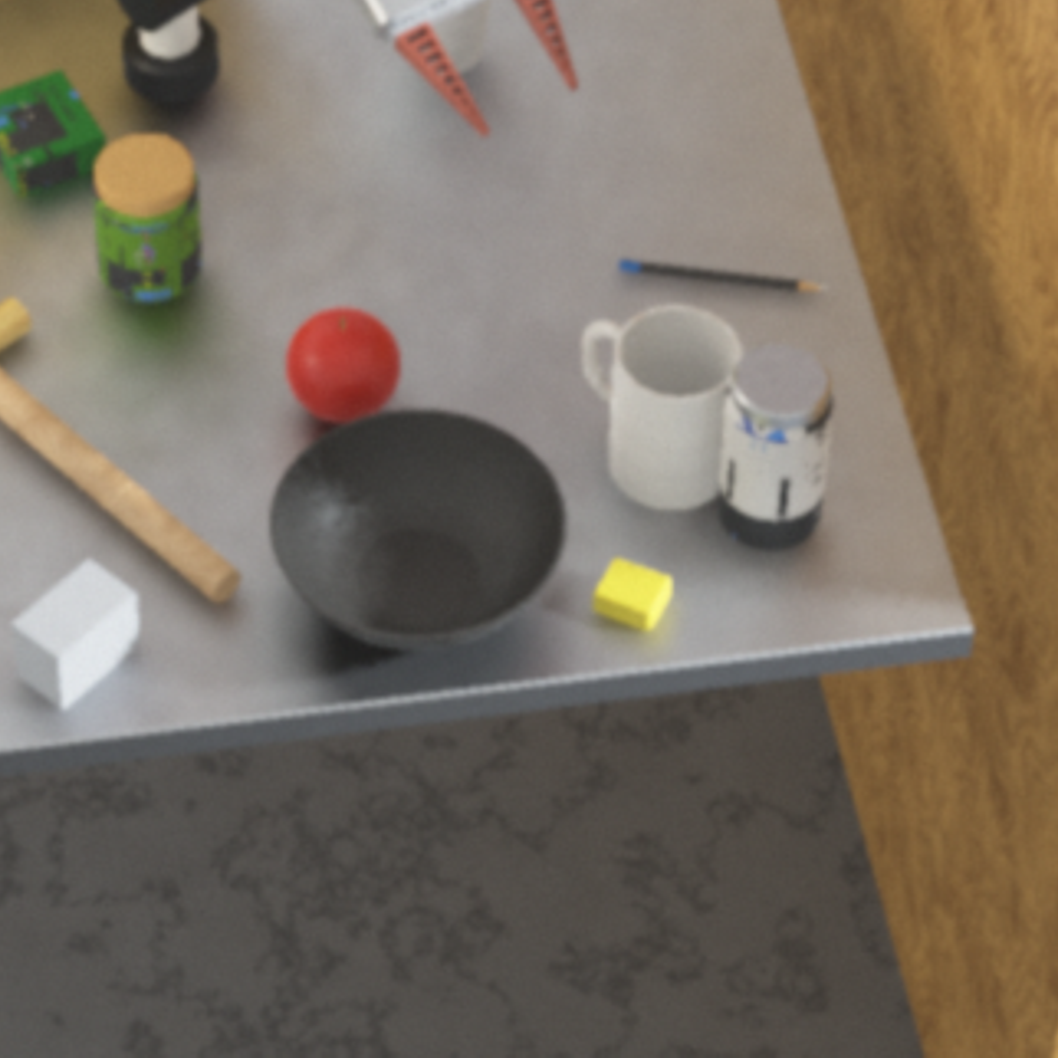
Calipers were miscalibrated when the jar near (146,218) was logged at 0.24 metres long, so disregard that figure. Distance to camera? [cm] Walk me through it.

True size ≈ 11.3 cm
Edges: (142, 135), (151, 299)
Size in pixels = √((151 − 142)² + (299 − 135)²) = 164 px
Focal length ≈ 4420 px
Depth = focal length × true size / size in pixels = 4420 × 11.3 / 164 = 304.5 cm
